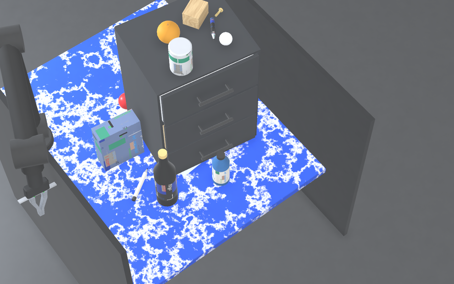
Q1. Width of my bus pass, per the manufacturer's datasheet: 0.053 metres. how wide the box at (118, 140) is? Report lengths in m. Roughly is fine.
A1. The physical width of the box at (118, 140) comes out to 0.2 metres.

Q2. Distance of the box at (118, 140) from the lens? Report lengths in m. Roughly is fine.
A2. Measured from the camera, the box at (118, 140) is 3.2 metres away.

